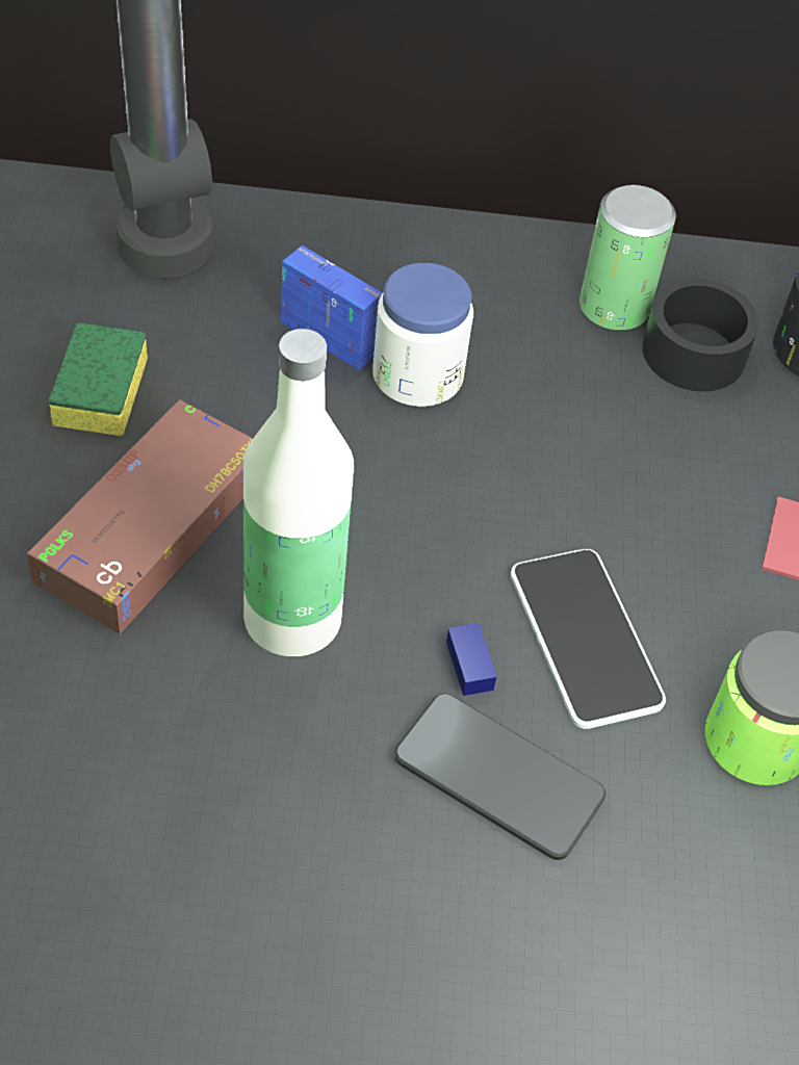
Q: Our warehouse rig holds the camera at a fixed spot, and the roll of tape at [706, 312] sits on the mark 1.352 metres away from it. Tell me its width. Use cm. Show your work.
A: Distance from the camera = 135.2 cm (as stated)
Edge pixels: (649, 318), (749, 351)
Span in the image = √((749 − 649)² + (351 − 318)²) = 105 px
Focal length ≈ 1620 px
Actual span = distance from the camera × span in the image ÷ focal length = 135.2 × 105 ÷ 1620 = 8.8 cm
